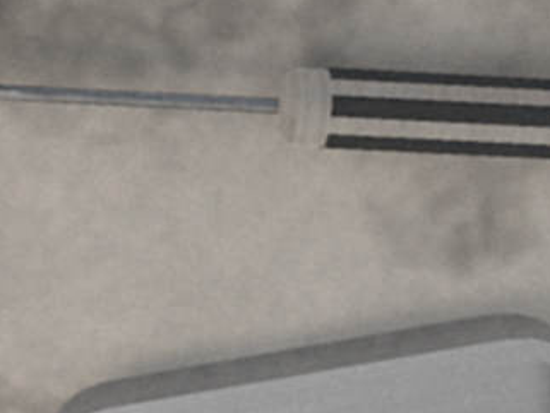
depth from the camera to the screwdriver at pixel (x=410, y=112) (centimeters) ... 20
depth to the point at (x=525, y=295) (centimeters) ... 24
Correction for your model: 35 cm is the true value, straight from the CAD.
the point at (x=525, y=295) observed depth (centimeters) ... 35
